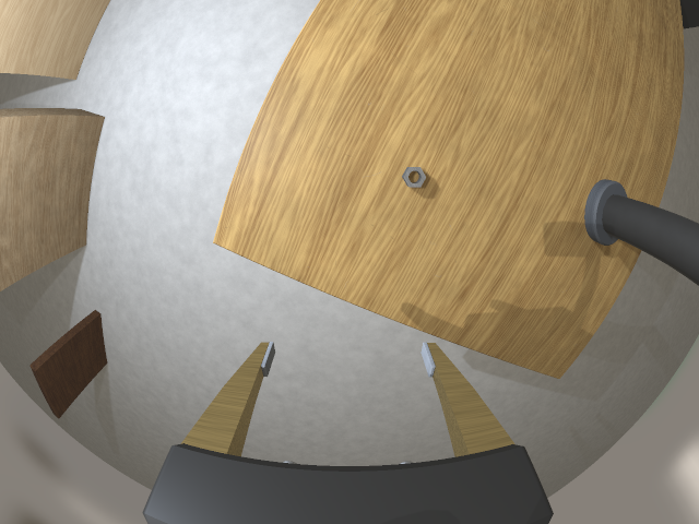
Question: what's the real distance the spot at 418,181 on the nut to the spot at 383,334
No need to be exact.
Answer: Around 89 centimeters.

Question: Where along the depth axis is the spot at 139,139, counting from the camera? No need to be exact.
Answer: Around 77 centimeters.

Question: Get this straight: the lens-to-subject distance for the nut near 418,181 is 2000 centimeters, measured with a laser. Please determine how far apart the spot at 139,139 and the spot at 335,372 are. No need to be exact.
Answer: Around 127 centimeters.

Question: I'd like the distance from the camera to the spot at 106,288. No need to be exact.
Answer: Around 100 centimeters.

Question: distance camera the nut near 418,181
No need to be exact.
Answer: I think there's been a mix-up: it looks like 25 centimeters, not 2000 centimeters.

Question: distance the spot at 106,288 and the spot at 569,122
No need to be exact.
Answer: Around 170 centimeters.

